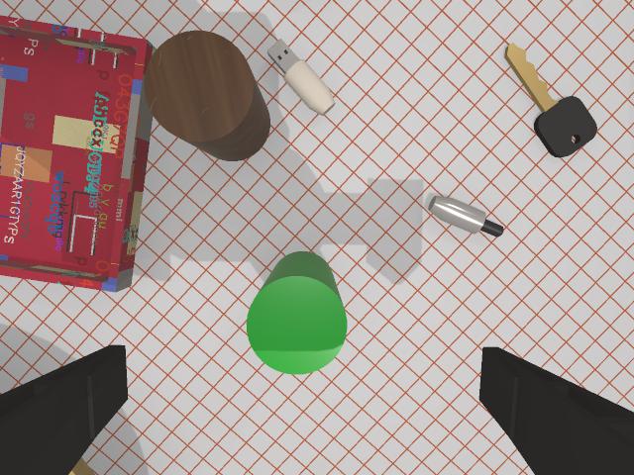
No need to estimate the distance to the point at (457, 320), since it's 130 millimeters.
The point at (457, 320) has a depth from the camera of 130 millimeters.
